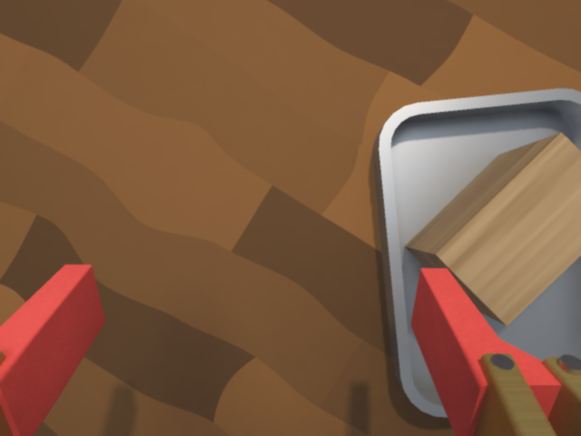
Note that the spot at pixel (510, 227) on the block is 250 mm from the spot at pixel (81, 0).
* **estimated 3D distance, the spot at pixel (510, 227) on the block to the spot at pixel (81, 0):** 250 mm
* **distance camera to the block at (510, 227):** 163 mm
